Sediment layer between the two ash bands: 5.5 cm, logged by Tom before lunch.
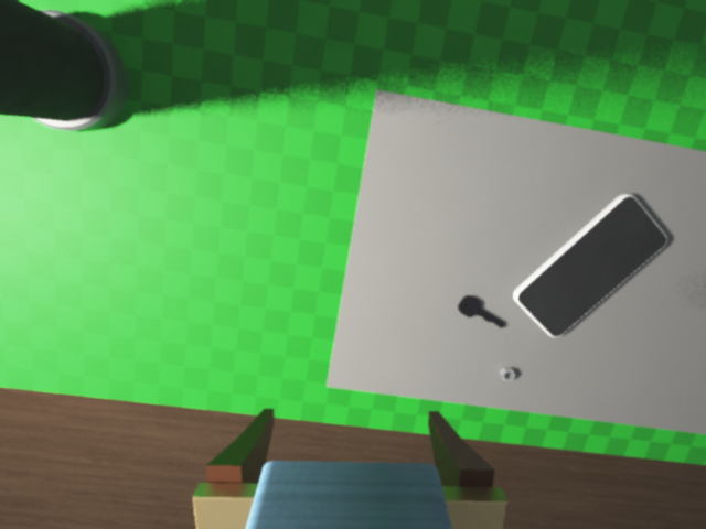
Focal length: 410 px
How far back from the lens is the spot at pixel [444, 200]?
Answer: about 38.5 cm
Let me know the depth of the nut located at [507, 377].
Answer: about 43.3 cm
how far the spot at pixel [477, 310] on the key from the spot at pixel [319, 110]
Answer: about 24.4 cm
